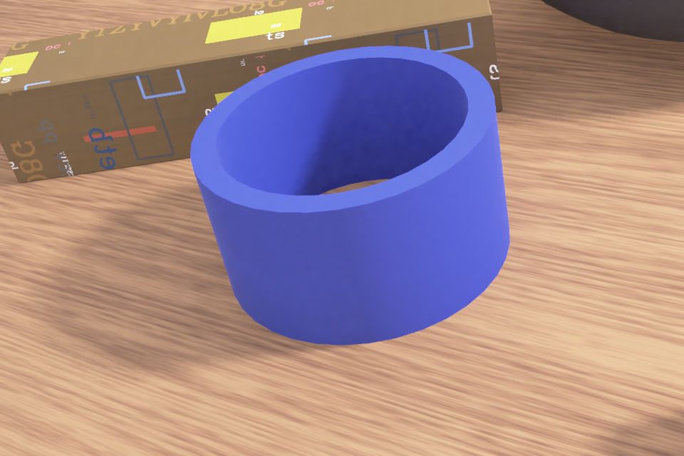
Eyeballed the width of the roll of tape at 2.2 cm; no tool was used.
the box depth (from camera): 37.5 cm
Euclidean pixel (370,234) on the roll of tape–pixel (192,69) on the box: 13.3 cm
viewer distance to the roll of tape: 27.4 cm
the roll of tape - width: 8.6 cm
